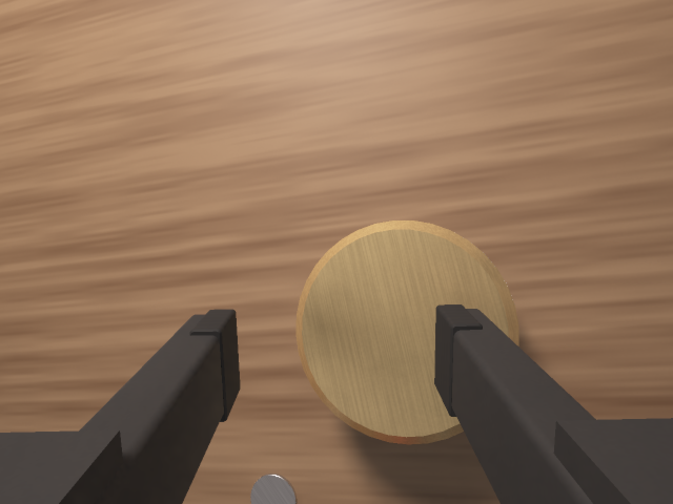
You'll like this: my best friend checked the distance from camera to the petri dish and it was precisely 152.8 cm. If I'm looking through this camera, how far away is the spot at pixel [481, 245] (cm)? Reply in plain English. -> Approximately 19.8 cm.
